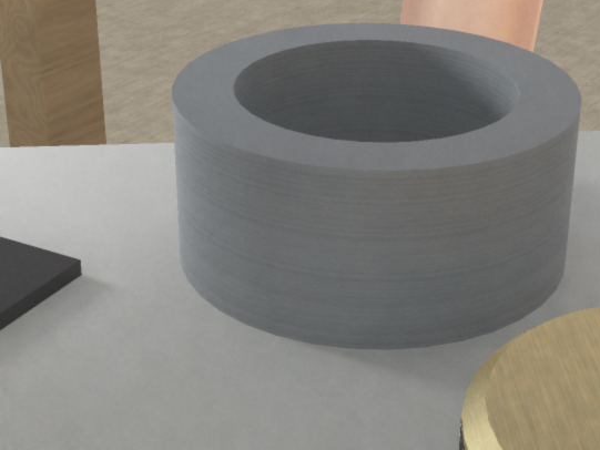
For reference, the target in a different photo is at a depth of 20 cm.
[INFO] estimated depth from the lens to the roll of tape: 29 cm.
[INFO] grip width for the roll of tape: 10 cm.
